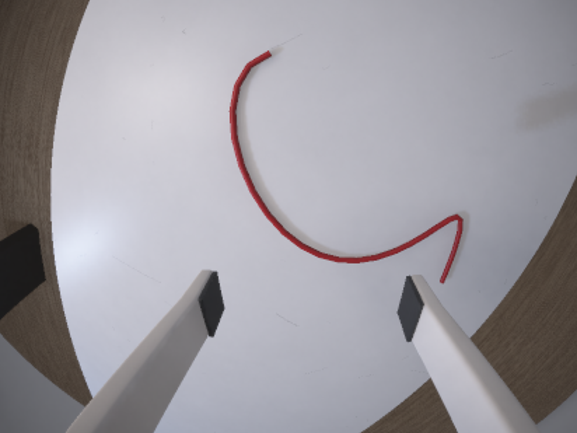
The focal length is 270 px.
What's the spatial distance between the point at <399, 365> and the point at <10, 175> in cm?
240.9 cm

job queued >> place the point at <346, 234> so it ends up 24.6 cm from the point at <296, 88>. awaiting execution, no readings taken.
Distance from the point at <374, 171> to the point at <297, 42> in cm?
11 cm

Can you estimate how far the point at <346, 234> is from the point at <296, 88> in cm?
11.8 cm

